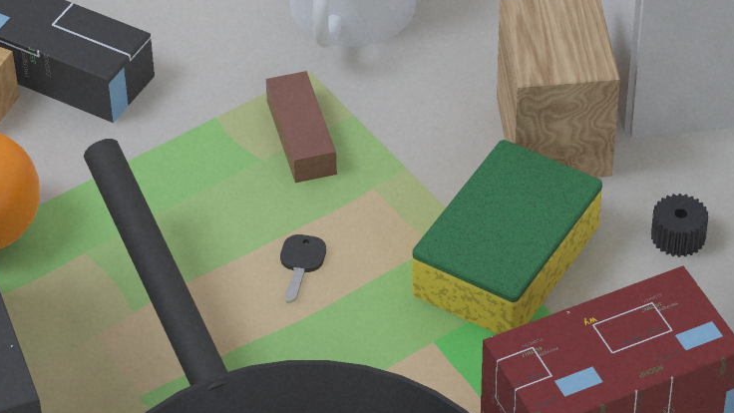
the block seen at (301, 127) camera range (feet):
5
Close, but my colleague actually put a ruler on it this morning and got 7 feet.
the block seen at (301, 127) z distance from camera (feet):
7
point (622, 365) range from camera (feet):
6.1
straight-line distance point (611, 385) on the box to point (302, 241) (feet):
1.1
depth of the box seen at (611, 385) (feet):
6.1
